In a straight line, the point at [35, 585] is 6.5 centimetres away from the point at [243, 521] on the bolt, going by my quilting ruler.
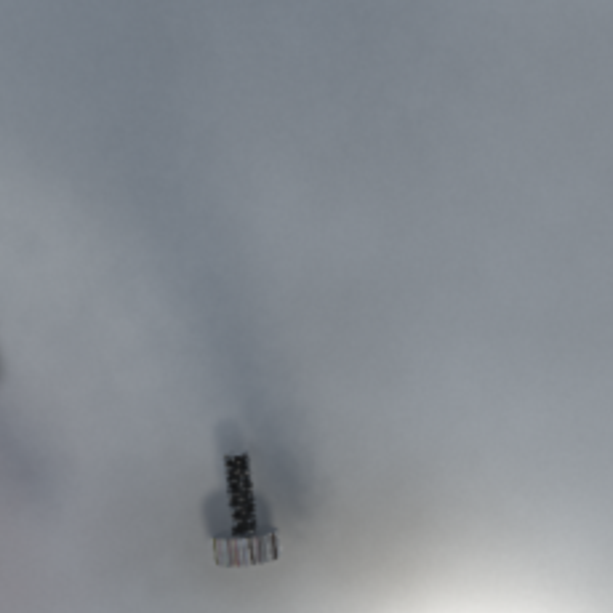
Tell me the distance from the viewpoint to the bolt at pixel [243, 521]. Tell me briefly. 25.7 centimetres from the camera.
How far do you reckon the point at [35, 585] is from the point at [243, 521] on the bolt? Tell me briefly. The answer is 6.5 centimetres.
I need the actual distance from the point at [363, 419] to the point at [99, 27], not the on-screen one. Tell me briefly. I get 12.7 centimetres.
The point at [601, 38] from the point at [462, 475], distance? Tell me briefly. I get 12.5 centimetres.
